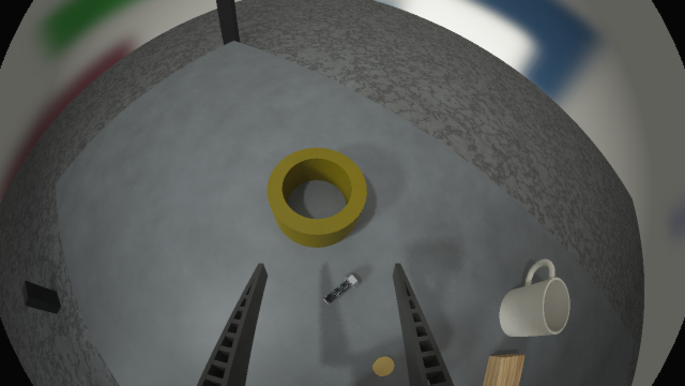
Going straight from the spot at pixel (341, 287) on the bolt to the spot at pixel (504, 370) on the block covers 244 mm.
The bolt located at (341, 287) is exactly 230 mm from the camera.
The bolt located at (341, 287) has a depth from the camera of 230 mm.
